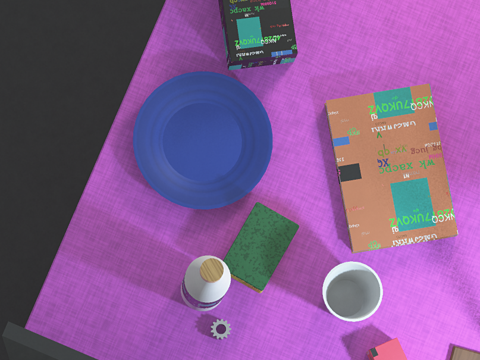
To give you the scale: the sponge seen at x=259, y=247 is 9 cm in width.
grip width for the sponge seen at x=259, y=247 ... 9 cm
